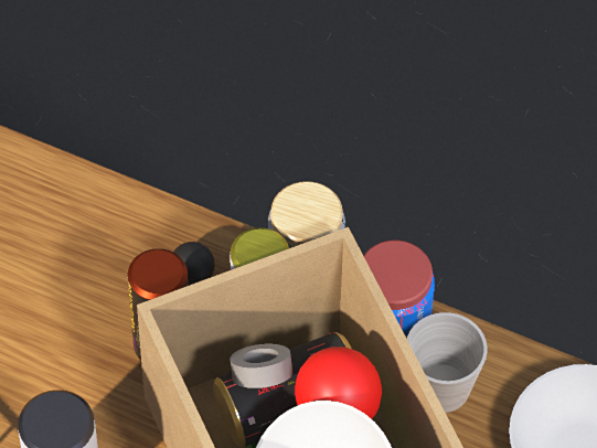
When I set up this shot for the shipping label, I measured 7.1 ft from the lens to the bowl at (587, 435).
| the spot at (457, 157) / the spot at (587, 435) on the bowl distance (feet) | 2.8 |
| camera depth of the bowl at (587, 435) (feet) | 7.1 |
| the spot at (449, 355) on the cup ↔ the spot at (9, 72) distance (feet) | 3.2 |
